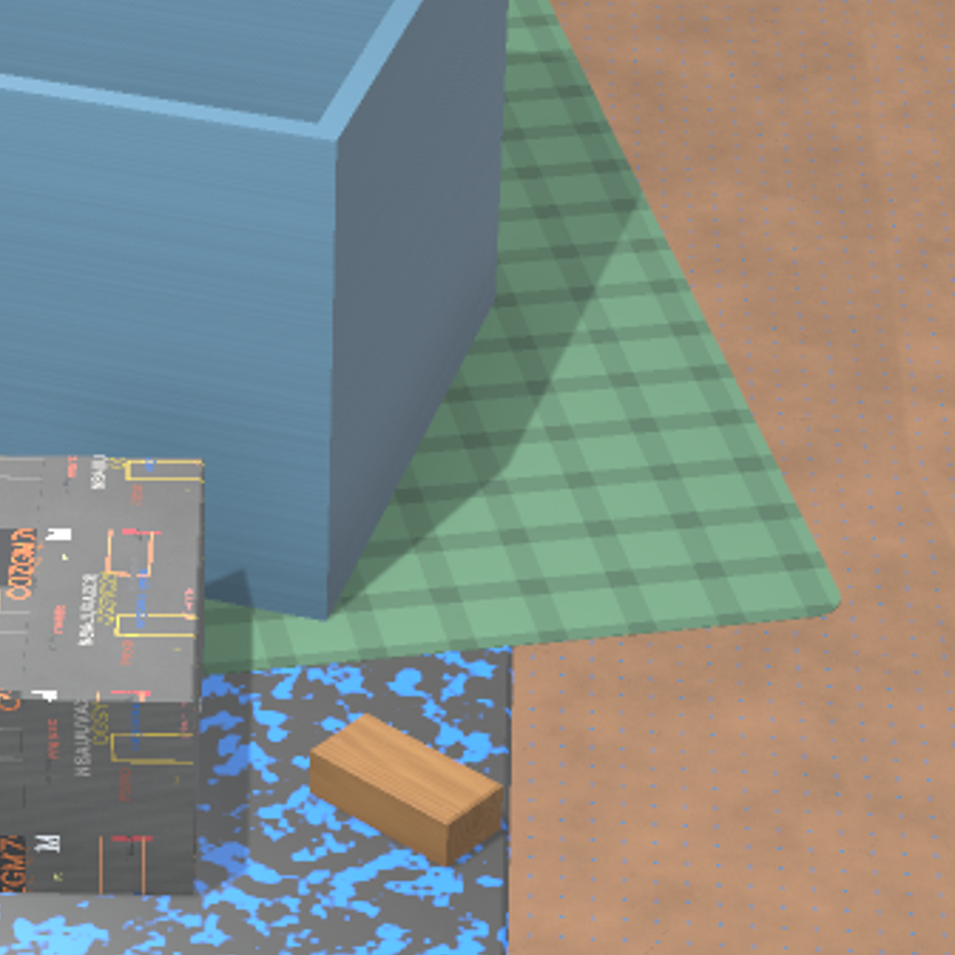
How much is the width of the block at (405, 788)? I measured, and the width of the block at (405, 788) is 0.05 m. 0.05 m
